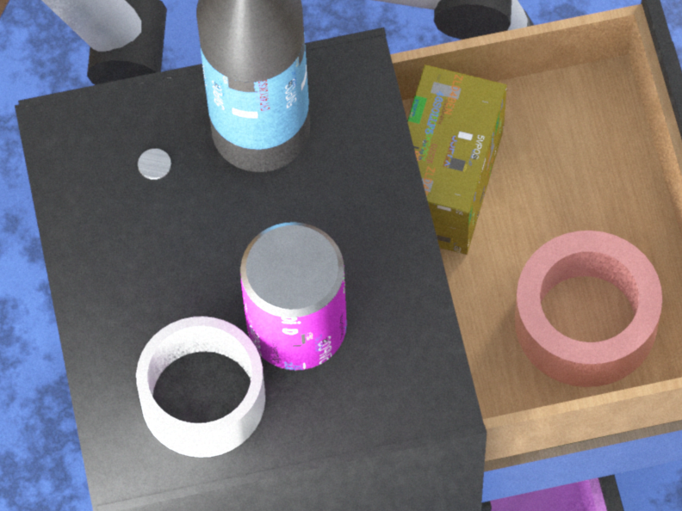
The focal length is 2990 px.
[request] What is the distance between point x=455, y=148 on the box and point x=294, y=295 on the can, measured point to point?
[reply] Approximately 0.24 m.
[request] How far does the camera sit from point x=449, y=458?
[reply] The camera is 2.23 m from point x=449, y=458.
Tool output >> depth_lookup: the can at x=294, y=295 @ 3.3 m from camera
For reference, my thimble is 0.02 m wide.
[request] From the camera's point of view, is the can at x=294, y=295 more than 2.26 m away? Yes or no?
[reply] Yes
